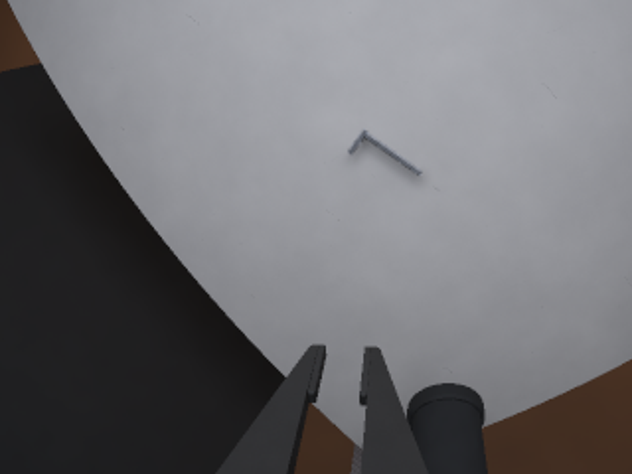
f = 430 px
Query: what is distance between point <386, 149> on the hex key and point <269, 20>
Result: ~142 mm
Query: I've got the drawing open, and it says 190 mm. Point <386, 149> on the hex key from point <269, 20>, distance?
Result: 190 mm
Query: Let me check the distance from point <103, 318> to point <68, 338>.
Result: ~100 mm
